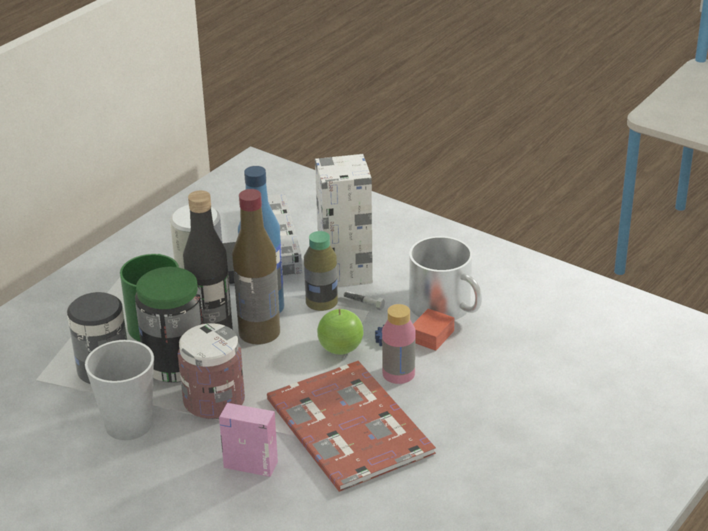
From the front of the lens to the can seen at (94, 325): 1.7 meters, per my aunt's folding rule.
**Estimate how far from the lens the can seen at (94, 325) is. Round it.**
The depth is 1.7 meters.

